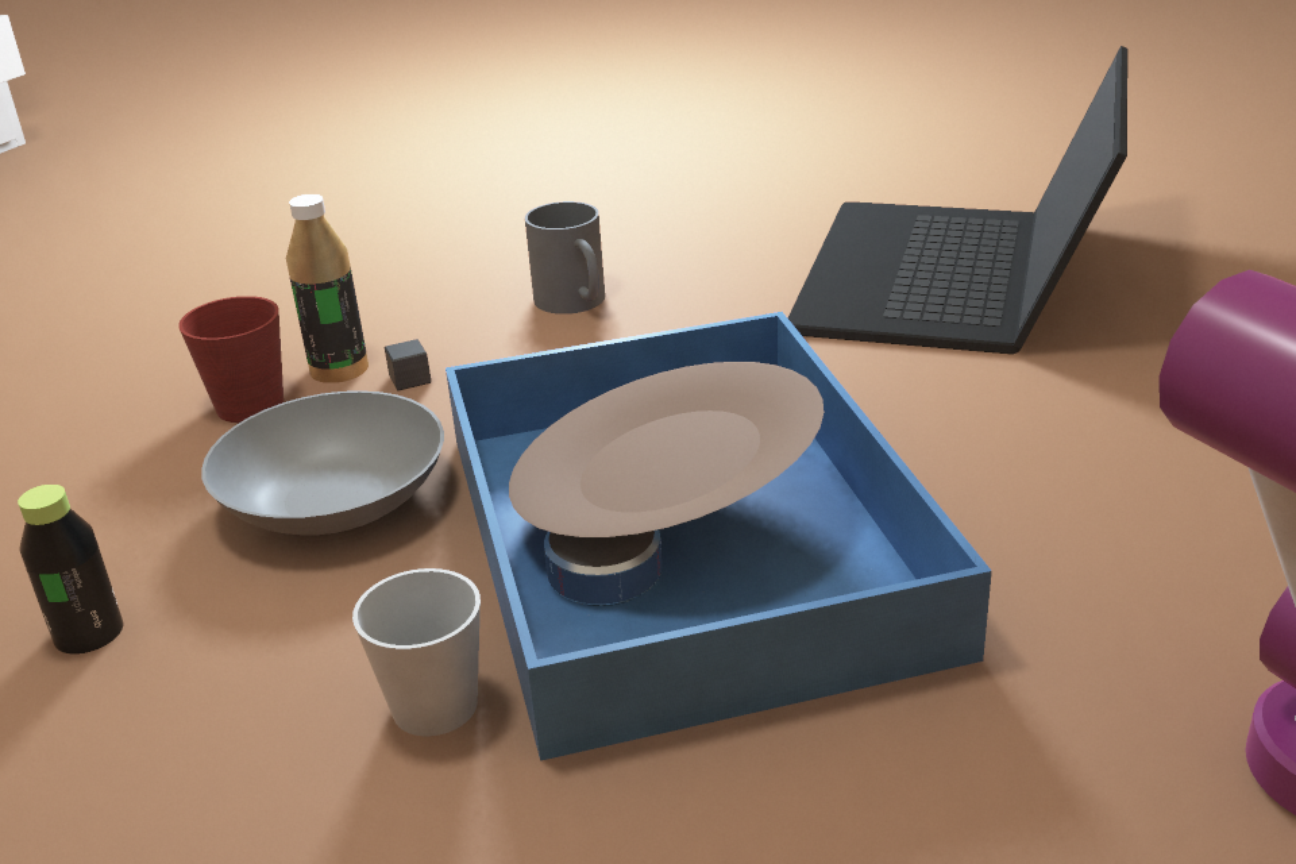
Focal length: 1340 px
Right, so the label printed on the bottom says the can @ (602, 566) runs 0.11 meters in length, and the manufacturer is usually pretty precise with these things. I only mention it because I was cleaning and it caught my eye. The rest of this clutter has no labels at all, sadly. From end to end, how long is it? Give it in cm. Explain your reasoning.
True span ≈ 11.0 cm, as given
Answer: 11.0 cm
